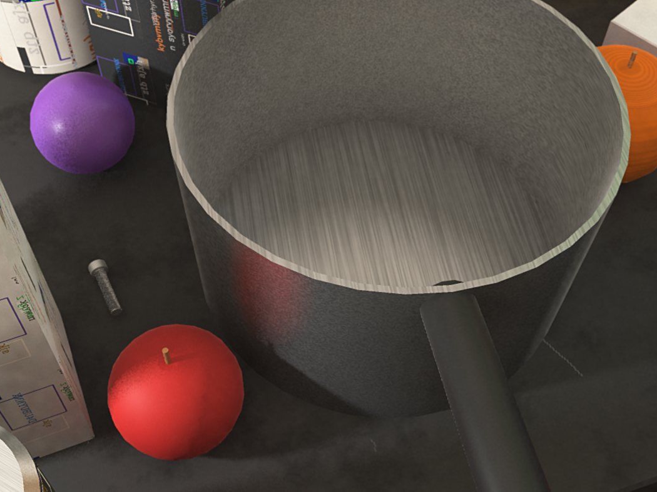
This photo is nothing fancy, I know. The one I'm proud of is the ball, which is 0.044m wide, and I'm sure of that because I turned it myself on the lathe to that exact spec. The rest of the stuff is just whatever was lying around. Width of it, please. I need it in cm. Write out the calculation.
Physical size ≈ 4.4 cm (from the question)
There's nothing to calculate: the width is 4.4 cm.
